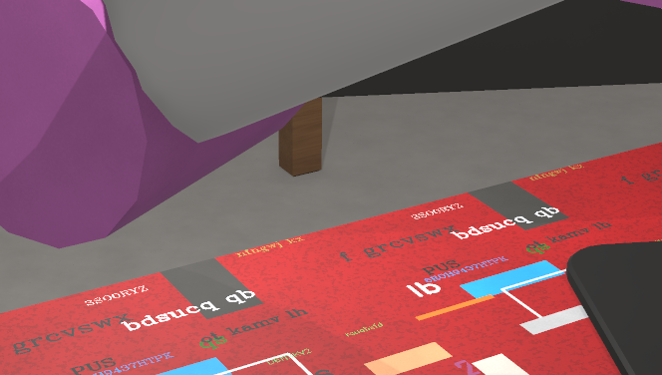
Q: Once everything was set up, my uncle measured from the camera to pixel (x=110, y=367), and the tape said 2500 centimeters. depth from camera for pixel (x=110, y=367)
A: About 72.1 centimeters, going by the photo. Is 2500 centimeters a typo?
